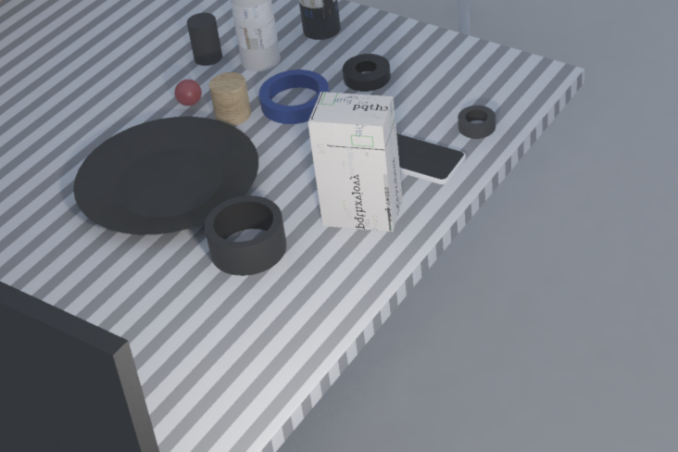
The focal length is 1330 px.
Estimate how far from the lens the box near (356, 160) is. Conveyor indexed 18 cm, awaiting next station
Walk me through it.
Actual span ~ 10.6 cm
Edge pixels: (314, 165), (398, 157)
Apparent span = sqrt((398 - 314)**2 + (165 - 157)**2) = 84 px
Distance from the camera = focal length * actual span / apparent span = 1330 * 10.6 / 84 = 167.8 cm
